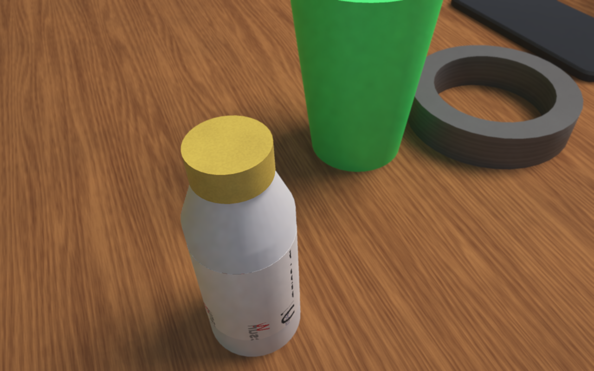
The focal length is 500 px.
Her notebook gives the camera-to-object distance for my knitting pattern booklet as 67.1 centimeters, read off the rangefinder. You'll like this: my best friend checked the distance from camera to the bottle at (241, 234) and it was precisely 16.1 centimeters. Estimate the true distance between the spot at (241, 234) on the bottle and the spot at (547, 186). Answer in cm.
19.9
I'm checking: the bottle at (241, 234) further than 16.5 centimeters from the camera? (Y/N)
N.
